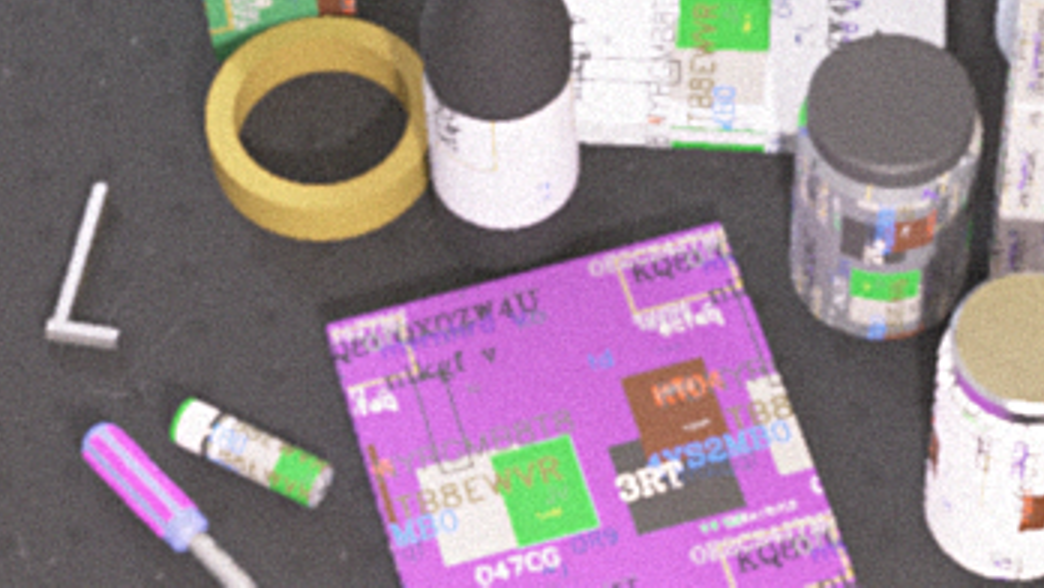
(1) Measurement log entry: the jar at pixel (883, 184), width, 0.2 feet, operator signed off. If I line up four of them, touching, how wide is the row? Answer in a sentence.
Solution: It works out to 0.8 feet.
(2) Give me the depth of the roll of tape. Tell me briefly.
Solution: 4.8 feet.
